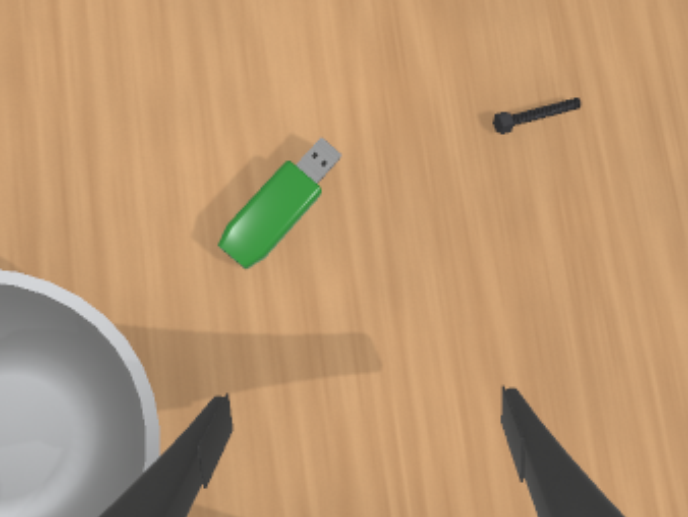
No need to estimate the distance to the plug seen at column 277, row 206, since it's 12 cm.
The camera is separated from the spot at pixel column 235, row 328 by 12 cm.
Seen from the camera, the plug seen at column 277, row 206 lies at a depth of 12 cm.
